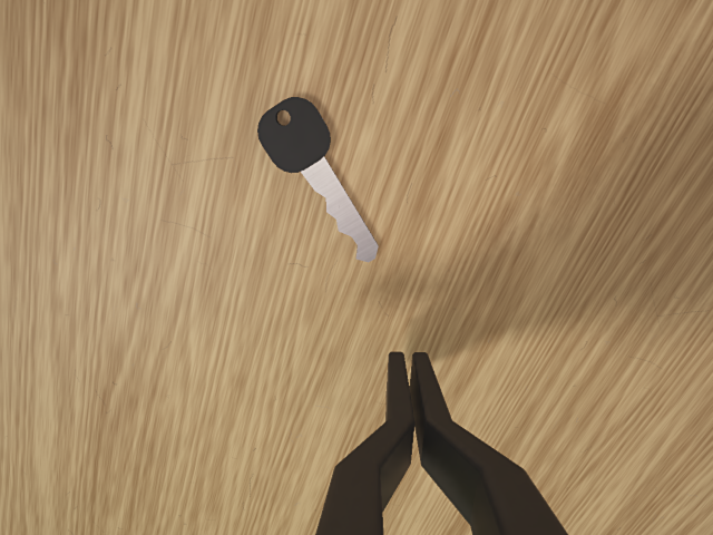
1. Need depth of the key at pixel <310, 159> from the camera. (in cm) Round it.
11 centimetres
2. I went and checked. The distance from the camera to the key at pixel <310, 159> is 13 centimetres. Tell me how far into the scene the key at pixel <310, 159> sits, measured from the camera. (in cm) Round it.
13 centimetres
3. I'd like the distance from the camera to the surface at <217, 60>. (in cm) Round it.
12 centimetres
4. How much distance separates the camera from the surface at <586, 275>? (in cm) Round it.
15 centimetres
